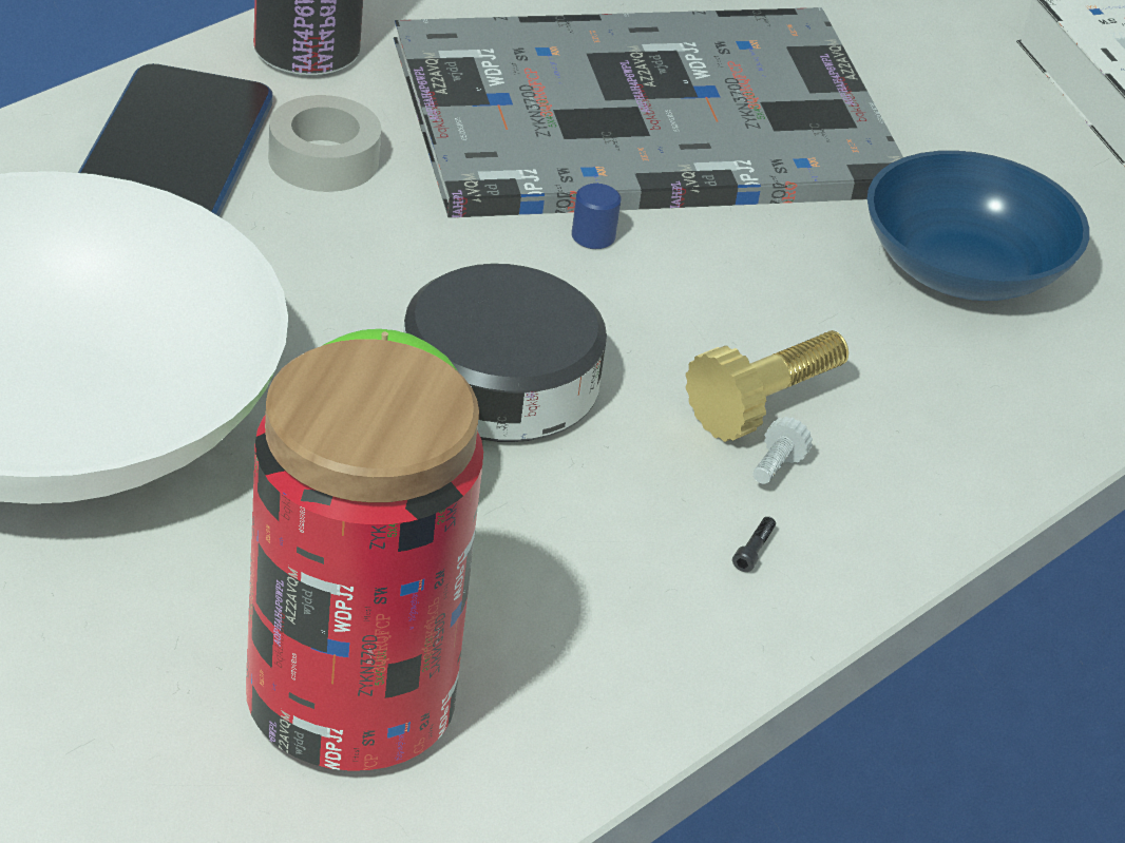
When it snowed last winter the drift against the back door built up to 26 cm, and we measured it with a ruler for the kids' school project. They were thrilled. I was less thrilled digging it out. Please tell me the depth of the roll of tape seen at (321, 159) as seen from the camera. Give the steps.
Physical size ≈ 5.1 cm
Opposite edges: (269, 143), (379, 143)
Size in pixels = 379 - 269 = 110 px
Focal length ≈ 2590 px
Distance = focal length × physical size / size in pixels = 2590 × 5.1 / 110 = 120.1 cm
